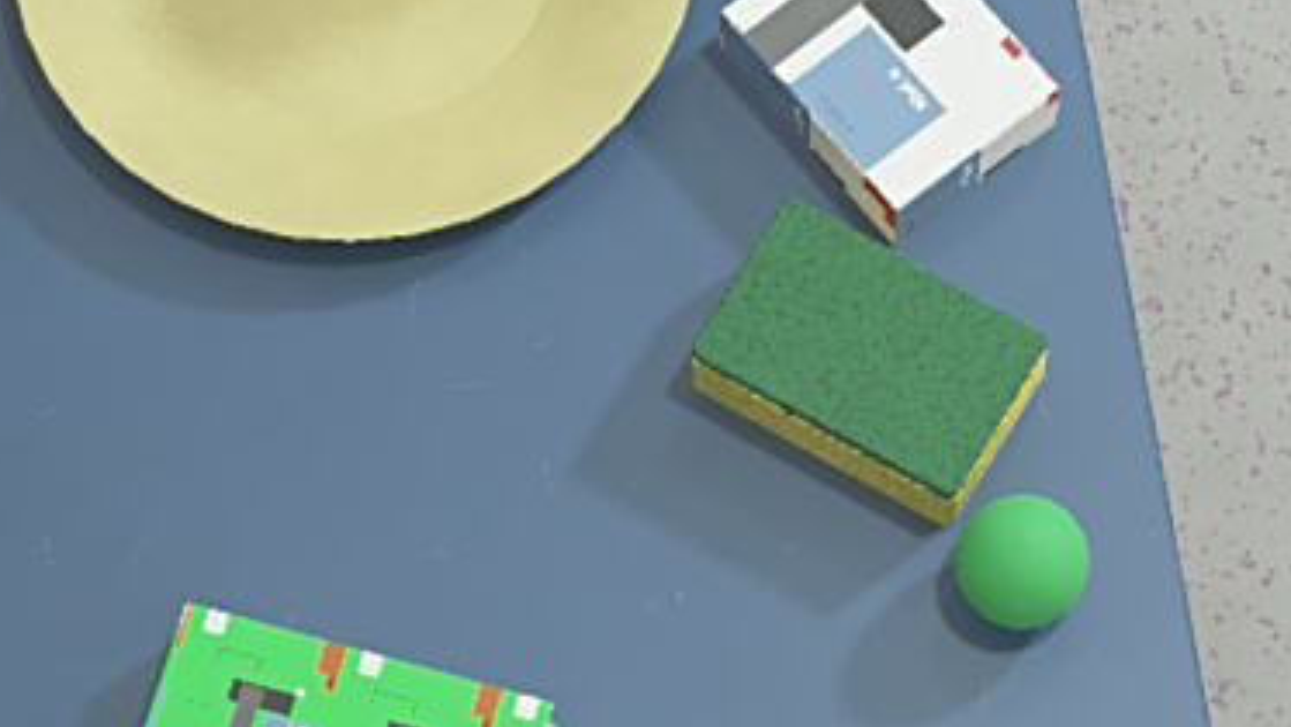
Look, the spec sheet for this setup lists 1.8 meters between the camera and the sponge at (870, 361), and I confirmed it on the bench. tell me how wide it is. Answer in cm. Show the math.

Depth = 180.0 cm (from the question)
Endpoints: (817, 452), (919, 267)
Apparent size = sqrt((919 - 817)^2 + (452 - 267)^2) = 211 px
Focal length ≈ 4430 px
Physical size = depth * apparent size / focal length = 180.0 * 211 / 4430 = 8.6 cm
